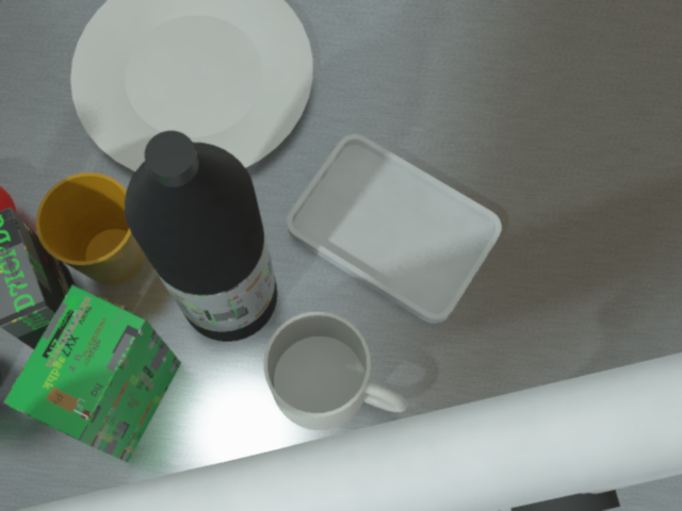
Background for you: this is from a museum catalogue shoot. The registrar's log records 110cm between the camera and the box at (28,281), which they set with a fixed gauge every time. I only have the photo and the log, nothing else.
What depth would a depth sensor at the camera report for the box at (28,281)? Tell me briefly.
I'll go with the given 110cm.
